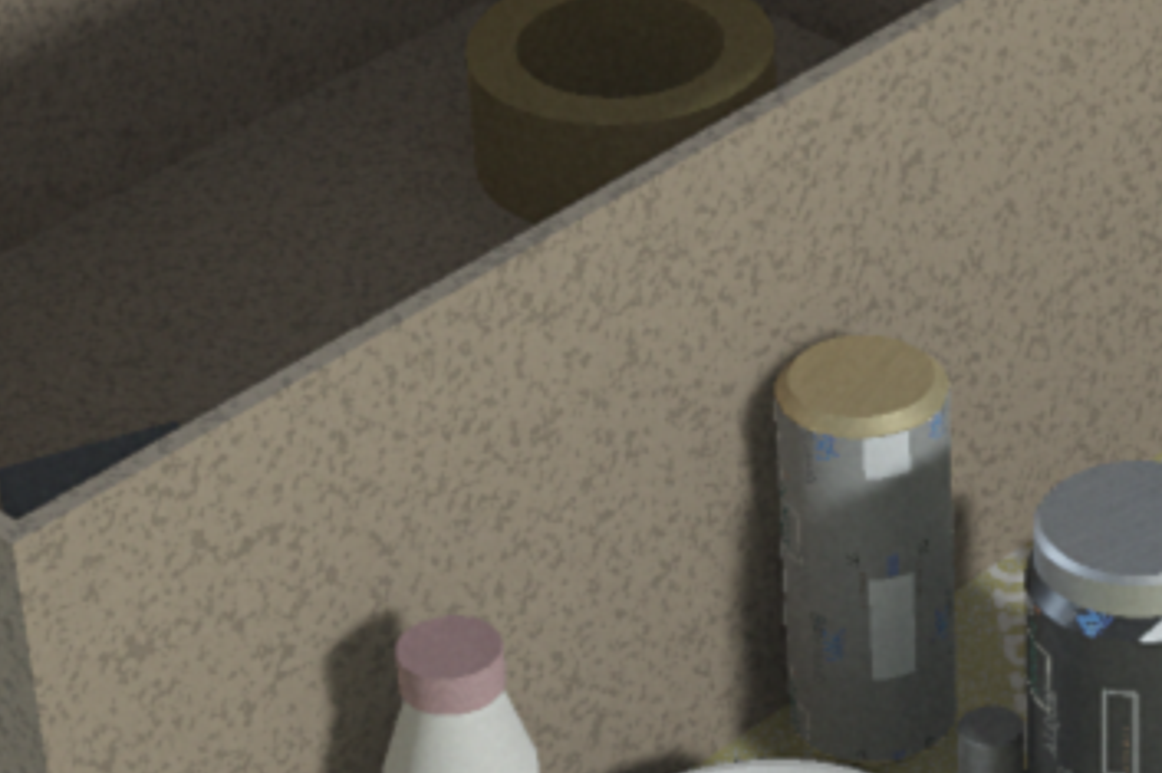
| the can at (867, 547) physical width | 5 cm |
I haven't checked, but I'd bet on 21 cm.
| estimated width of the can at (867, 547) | 5 cm |
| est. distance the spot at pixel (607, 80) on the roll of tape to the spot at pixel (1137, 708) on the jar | 54 cm |
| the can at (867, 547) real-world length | 14 cm |
